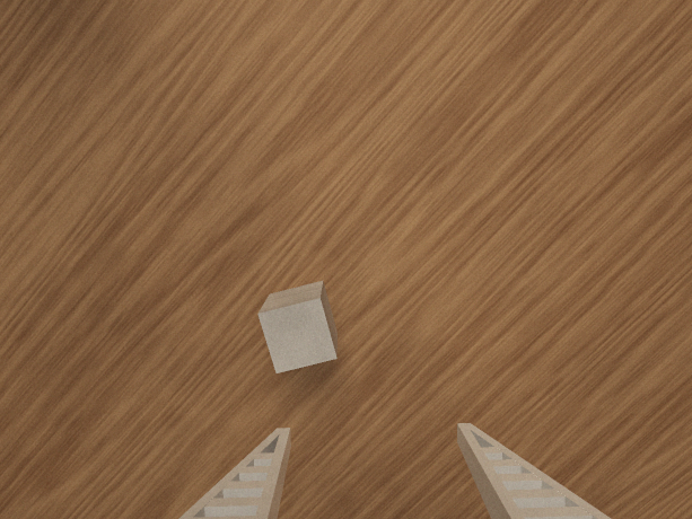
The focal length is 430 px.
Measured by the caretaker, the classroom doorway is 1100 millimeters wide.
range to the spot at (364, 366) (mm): 243
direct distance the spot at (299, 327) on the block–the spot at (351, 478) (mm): 117
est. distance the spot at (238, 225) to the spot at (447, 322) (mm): 127
